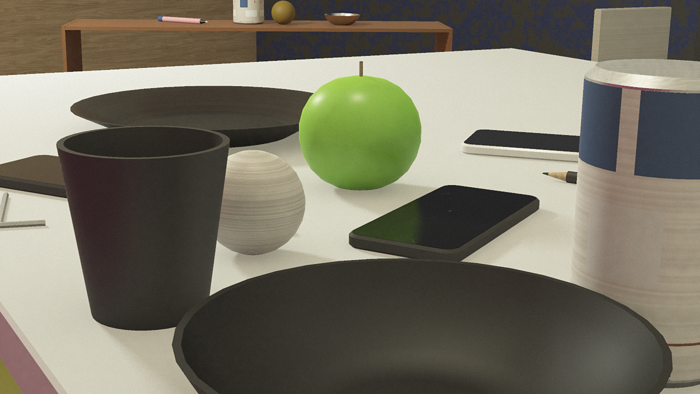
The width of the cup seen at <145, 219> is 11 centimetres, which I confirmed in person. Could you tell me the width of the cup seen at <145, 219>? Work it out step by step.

Real size ≈ 11.0 cm (from the question)
Answer: 11.0 cm
